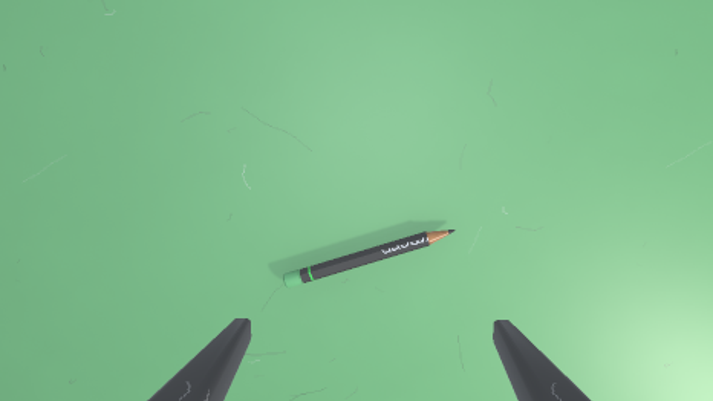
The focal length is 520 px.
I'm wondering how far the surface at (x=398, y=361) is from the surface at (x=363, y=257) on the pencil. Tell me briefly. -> Just about 7 cm.
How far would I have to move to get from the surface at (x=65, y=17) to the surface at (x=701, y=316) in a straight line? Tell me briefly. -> ~38.3 cm
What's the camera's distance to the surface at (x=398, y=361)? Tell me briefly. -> Looks like 30.7 cm.
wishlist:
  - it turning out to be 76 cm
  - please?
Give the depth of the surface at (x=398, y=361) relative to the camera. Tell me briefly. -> 30.7 cm, roughly.
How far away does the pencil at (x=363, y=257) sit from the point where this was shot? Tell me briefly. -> Approximately 28.5 cm.
